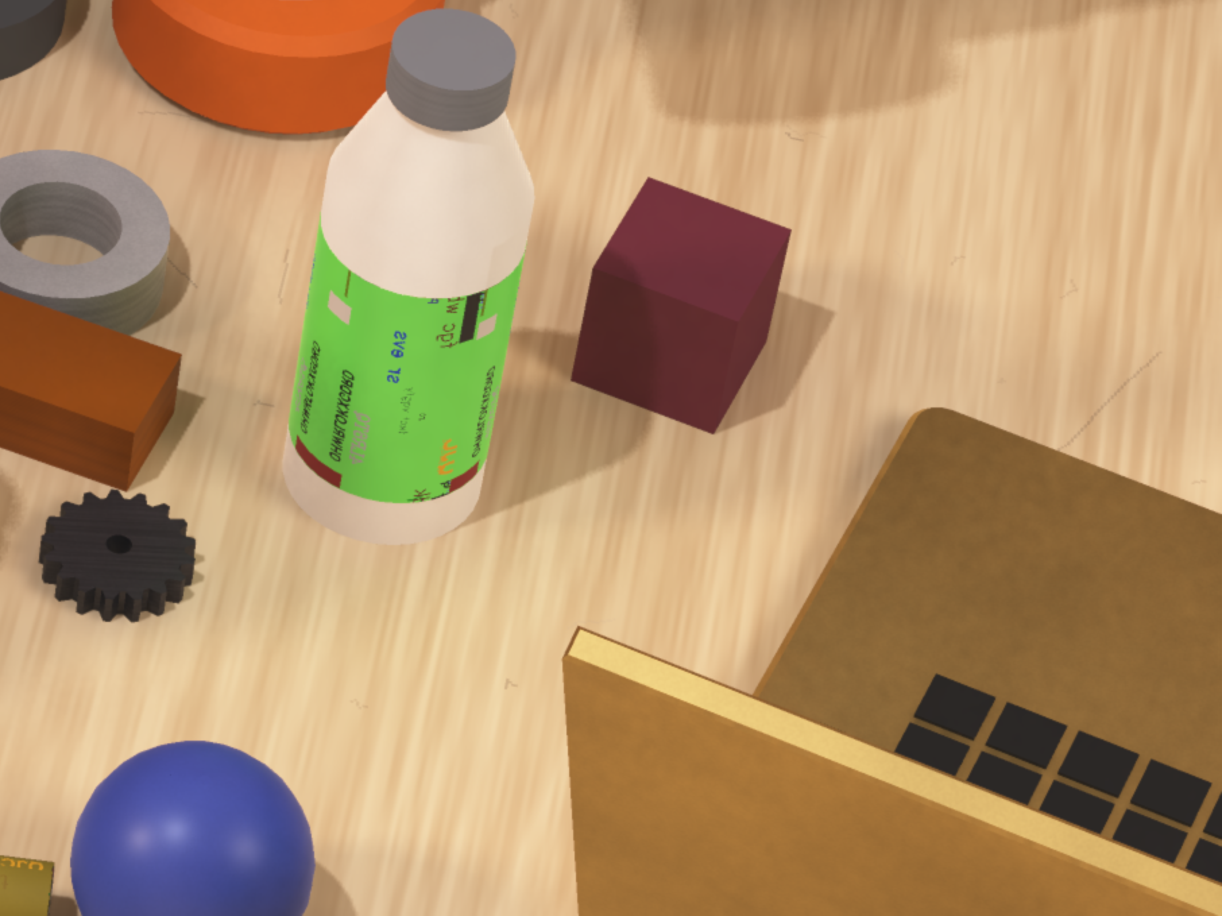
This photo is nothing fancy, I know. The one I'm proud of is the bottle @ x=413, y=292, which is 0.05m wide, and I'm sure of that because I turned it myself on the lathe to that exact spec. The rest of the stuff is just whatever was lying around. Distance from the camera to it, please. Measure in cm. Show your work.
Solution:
True size ≈ 5.0 cm (given)
Edge pixels: (314, 259), (517, 293)
Size in pixels = √((517 - 314)² + (293 - 259)²) = 206 px
Focal length ≈ 6180 px
Depth = focal length × true size / size in pixels = 6180 × 5.0 / 206 = 150.0 cm
